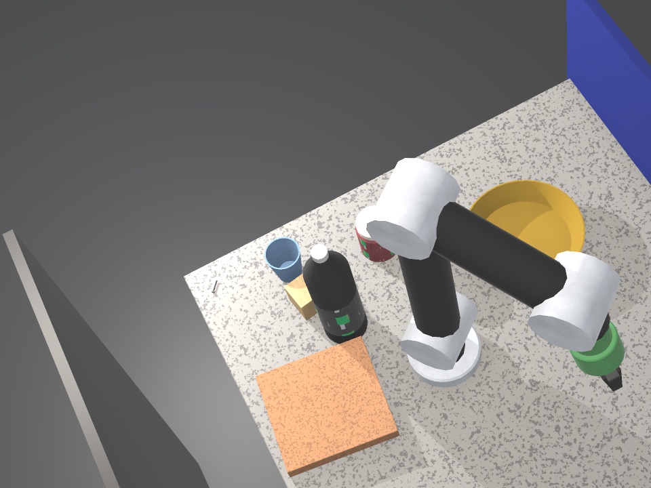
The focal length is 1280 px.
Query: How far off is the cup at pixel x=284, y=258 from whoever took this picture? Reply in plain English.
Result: Along the camera's viewing axis, the cup at pixel x=284, y=258 is 2.62 m out.
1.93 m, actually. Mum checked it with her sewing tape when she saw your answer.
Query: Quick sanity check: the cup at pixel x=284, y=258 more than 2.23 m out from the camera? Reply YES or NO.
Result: NO
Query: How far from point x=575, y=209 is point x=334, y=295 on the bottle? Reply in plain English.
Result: As the crow flies, point x=334, y=295 on the bottle to point x=575, y=209 is 0.4 m.
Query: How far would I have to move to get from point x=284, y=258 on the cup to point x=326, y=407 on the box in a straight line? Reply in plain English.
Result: Measured in 3D, the distance from point x=284, y=258 on the cup to point x=326, y=407 on the box is 0.26 m.
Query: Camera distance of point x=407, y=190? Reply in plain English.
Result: Seen from the camera, point x=407, y=190 lies at a depth of 1.43 m.
